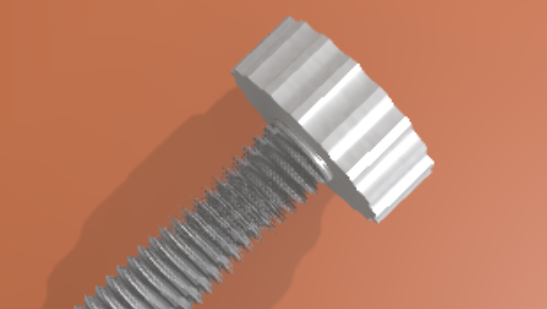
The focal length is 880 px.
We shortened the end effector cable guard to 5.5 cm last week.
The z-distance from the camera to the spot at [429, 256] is 19 cm.
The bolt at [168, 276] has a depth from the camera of 15 cm.
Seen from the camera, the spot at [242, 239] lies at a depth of 16 cm.
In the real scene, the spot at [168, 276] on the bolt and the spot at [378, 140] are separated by 4 cm, point to point.
